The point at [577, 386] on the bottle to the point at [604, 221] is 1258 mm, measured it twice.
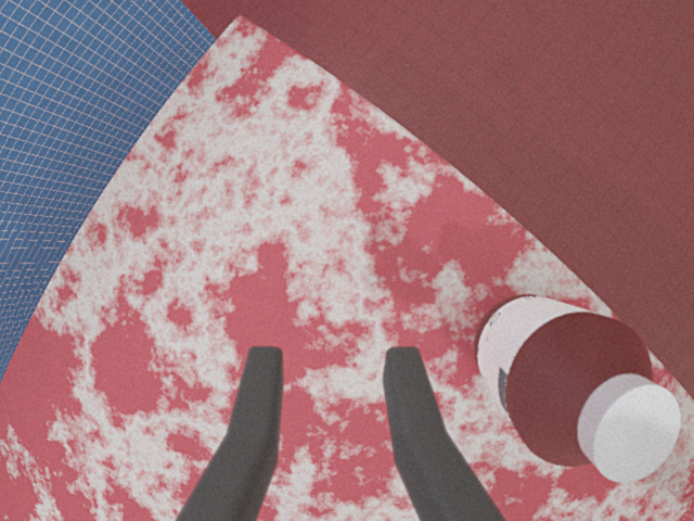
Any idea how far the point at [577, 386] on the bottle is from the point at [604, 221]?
The answer is 1258 mm.
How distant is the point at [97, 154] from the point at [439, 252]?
It comes to 567 mm.
